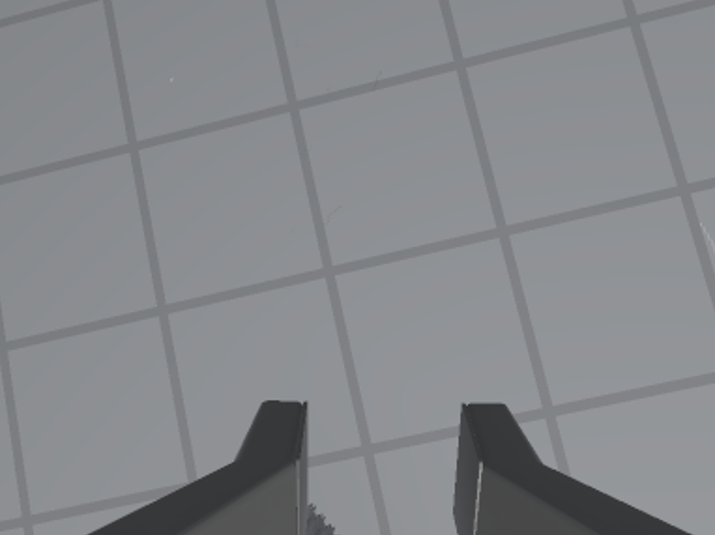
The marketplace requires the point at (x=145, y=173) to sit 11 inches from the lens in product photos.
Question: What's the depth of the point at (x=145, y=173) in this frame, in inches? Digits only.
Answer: 7.2

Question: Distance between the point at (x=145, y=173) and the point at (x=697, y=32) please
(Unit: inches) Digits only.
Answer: 6.5

